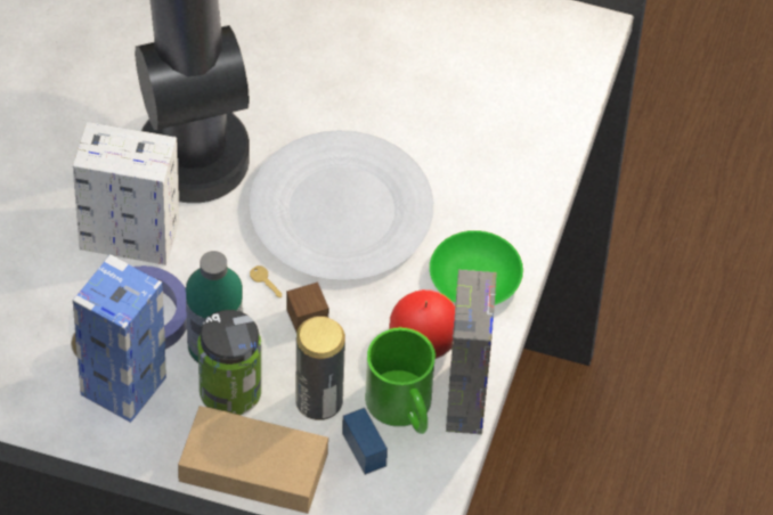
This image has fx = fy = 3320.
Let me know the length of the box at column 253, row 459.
Roughly 0.15 meters.
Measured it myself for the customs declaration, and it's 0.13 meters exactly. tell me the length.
It's 0.13 meters long.
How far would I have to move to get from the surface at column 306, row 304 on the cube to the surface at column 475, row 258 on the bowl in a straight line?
It comes to 0.19 meters.
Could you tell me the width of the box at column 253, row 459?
0.07 meters
